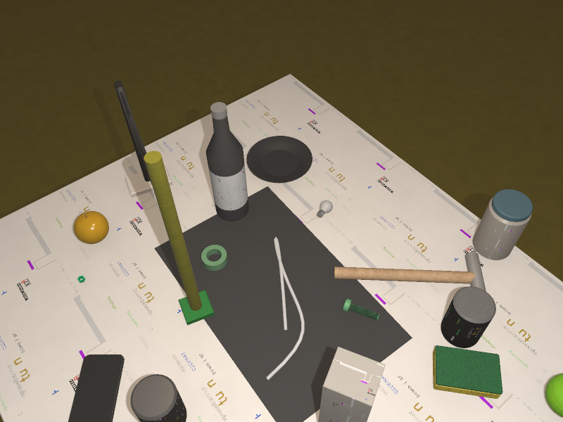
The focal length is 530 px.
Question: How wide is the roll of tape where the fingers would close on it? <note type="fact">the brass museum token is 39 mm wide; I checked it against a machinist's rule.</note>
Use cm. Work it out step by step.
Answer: Depth ≈ 111.2 cm
Edges: (201, 257), (226, 257)
Size in the image = 226 − 201 = 25 px
Real size = depth × size in the image ÷ focal length = 111.2 × 25 ÷ 530 = 5.2 cm
